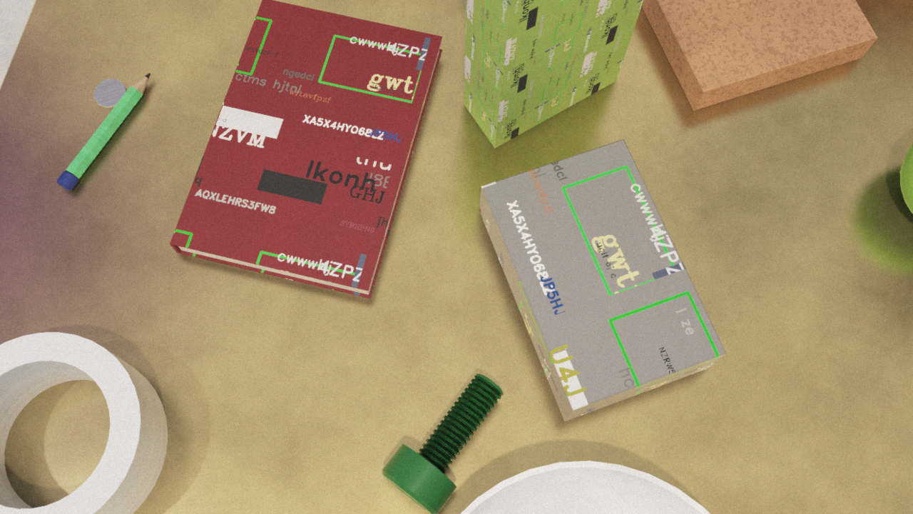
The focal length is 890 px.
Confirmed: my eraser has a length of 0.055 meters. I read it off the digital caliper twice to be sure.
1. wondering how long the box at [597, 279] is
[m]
Roughly 0.142 meters at its longest.
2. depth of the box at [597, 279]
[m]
The depth is 0.5 meters.
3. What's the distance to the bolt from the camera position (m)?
Around 0.478 meters.
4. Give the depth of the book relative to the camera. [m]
That's 0.551 meters.
